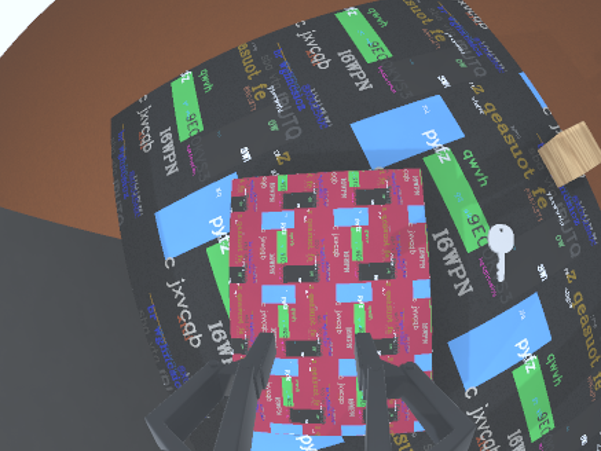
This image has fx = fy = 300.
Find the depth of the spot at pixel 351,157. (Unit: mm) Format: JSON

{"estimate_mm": 270}

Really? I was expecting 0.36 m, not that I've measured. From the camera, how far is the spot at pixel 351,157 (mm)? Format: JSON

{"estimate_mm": 270}

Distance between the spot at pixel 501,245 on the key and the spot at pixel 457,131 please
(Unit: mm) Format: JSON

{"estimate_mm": 118}

